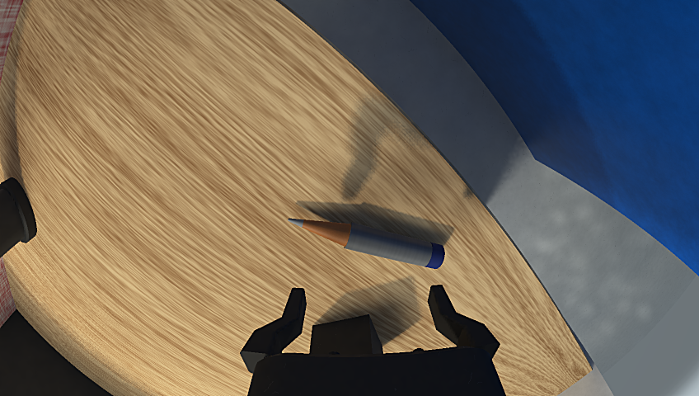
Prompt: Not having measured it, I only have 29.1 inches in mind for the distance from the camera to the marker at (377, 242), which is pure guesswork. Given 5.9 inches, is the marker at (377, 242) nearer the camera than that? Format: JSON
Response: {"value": false}

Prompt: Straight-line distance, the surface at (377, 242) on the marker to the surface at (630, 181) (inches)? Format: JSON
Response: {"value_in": 26.3}

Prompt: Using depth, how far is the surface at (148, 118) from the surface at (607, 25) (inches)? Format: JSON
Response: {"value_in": 21.5}

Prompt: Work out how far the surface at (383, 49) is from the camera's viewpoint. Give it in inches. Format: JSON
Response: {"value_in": 32.6}

